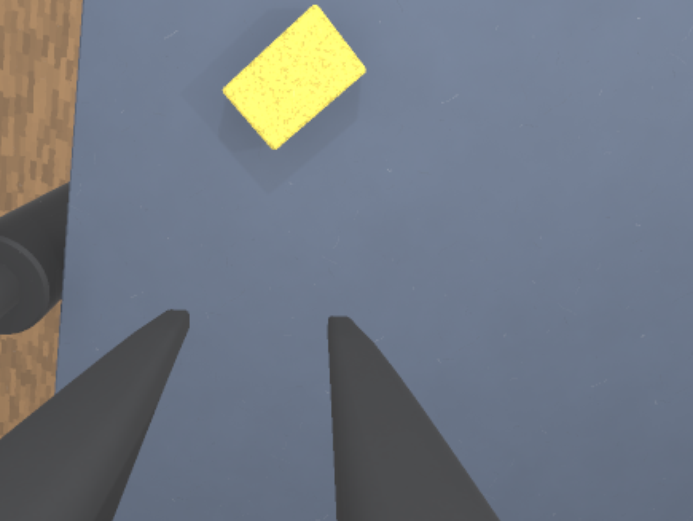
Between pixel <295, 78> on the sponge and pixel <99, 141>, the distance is 16 cm.
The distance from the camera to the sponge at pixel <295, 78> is 34.8 cm.
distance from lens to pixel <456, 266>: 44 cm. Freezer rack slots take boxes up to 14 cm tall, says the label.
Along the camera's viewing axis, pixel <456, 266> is 44 cm out.
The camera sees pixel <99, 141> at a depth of 37.7 cm.
